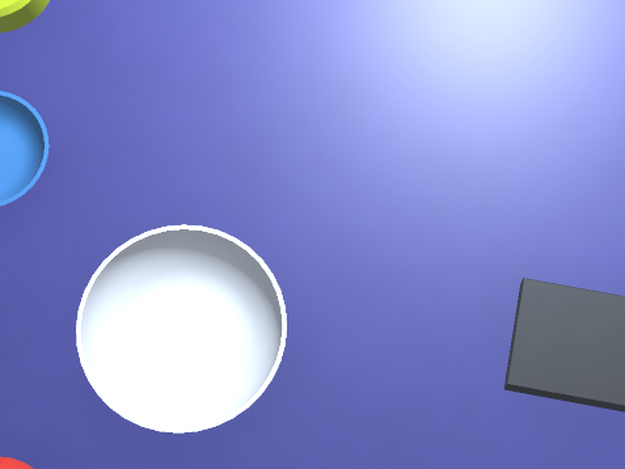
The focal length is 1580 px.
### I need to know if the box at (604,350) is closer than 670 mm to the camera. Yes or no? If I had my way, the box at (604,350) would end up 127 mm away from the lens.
No

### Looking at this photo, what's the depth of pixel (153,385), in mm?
1045 mm

